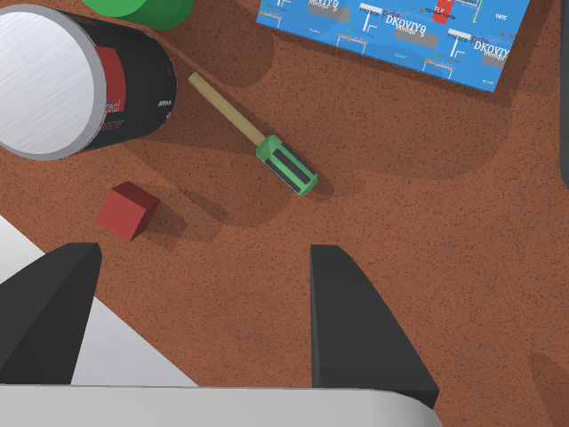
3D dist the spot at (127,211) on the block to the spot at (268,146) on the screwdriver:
4.2 inches
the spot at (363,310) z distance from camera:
3.7 inches
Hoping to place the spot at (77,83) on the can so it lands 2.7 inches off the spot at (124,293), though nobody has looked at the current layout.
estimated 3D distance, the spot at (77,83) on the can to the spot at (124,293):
7.8 inches
